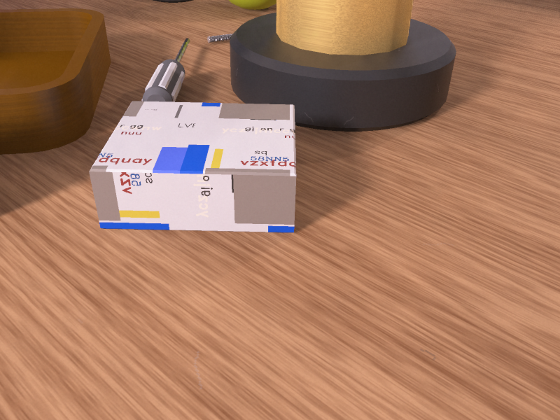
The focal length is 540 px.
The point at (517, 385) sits 0.161m from the camera.
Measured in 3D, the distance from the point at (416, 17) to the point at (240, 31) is 0.243m.
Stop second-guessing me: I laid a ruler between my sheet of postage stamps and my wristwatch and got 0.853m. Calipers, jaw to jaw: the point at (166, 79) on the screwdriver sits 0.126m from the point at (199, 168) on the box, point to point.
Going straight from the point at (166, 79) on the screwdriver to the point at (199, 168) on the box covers 0.126m.
